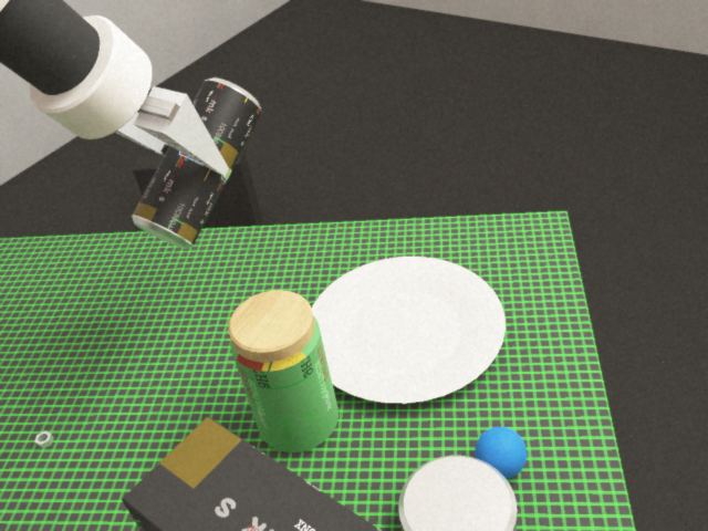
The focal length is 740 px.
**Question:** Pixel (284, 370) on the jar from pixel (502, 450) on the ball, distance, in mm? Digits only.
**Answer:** 175

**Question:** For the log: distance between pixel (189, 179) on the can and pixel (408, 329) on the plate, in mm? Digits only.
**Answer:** 258

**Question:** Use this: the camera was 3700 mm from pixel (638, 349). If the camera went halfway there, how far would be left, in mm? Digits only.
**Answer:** 1850

